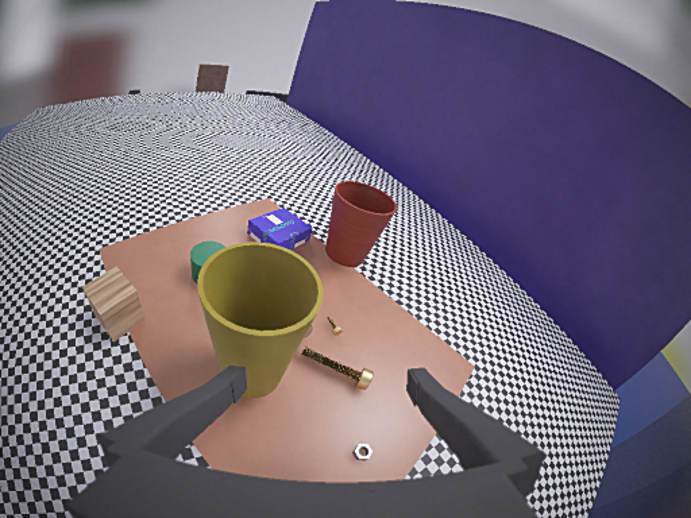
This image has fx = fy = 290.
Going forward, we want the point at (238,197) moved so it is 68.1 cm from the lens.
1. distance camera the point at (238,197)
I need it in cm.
42.8 centimeters
